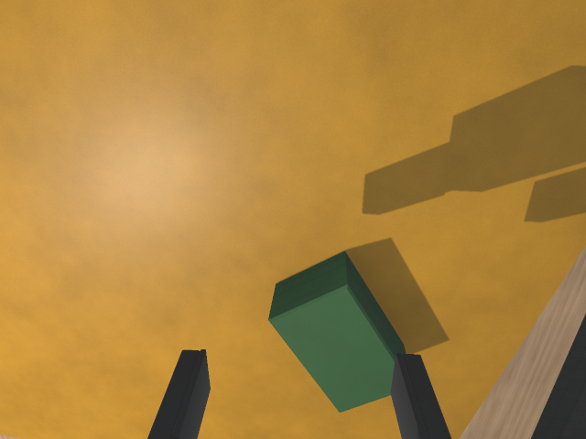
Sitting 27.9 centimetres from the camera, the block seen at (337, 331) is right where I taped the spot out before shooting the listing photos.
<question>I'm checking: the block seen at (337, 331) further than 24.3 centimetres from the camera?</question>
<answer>Yes</answer>
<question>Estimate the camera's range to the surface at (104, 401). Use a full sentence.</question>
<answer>Along the camera's viewing axis, the surface at (104, 401) is 40.4 centimetres out.</answer>
